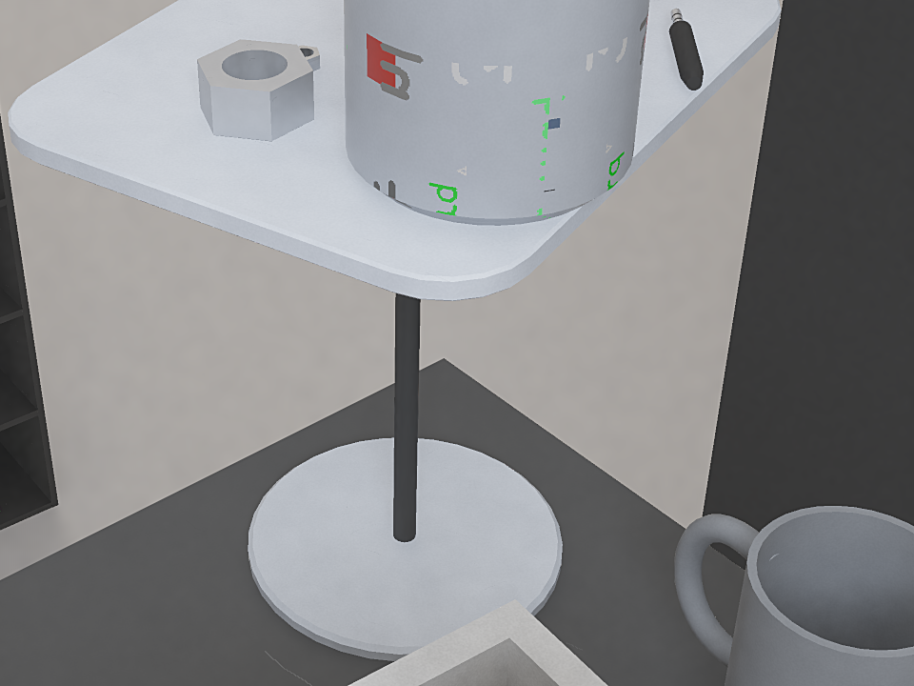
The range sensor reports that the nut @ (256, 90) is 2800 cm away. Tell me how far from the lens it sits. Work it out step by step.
2800 cm can't be right, so I'll go by the picture.
True span ~ 3.4 cm
Opposite edges: (199, 90), (312, 90)
Apparent span = 312 - 199 = 113 px
Focal length ~ 1670 px
Depth = focal length * true span / apparent span = 1670 * 3.4 / 113 = 50.2 cm
